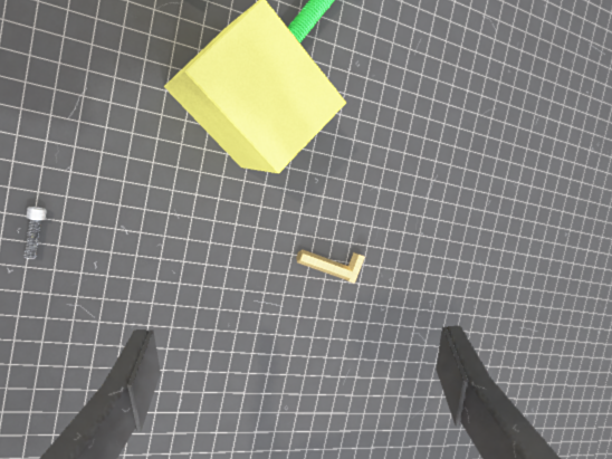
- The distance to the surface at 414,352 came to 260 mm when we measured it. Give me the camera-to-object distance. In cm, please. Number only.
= 26
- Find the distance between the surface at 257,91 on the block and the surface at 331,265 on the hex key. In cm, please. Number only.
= 9.2
